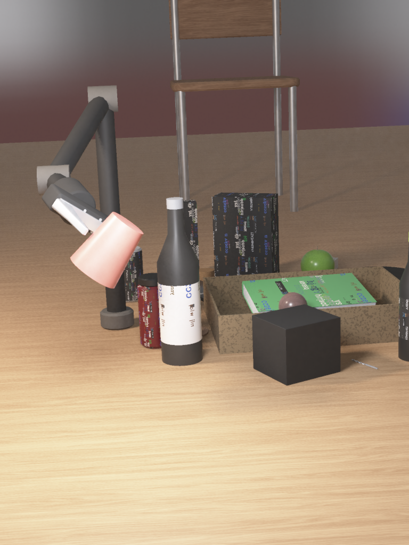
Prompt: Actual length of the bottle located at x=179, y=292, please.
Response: 0.31 m.

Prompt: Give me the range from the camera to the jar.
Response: 1.67 m.

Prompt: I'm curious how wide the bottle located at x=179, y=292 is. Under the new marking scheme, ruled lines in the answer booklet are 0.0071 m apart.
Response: 0.07 m.

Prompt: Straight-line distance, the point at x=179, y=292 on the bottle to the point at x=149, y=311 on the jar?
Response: 0.13 m.

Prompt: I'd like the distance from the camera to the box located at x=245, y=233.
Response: 2.08 m.

